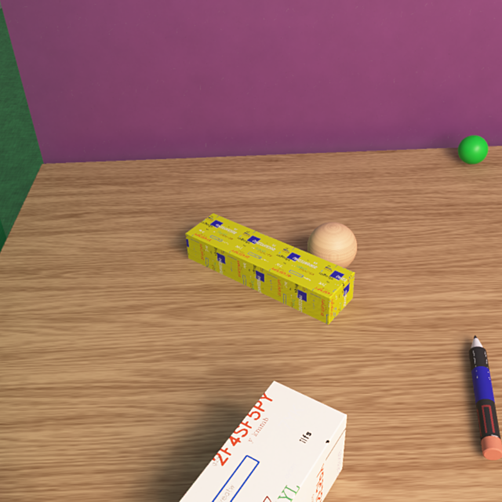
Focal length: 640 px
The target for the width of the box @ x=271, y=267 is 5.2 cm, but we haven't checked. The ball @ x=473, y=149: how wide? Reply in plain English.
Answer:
Just about 3.8 cm.
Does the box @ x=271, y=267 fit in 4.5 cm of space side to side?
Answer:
no
